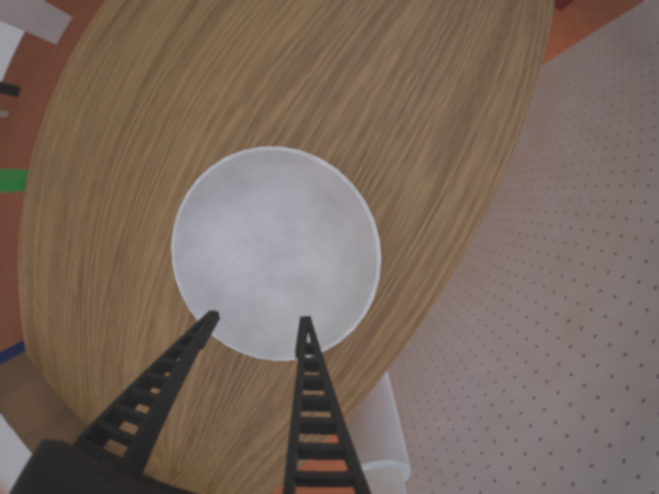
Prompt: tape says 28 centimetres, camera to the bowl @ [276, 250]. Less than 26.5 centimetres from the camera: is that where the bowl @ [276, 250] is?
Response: No.

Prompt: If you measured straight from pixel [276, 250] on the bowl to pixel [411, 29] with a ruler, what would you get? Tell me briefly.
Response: I get 31.2 centimetres.

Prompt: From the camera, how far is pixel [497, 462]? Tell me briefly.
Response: 36.4 centimetres.

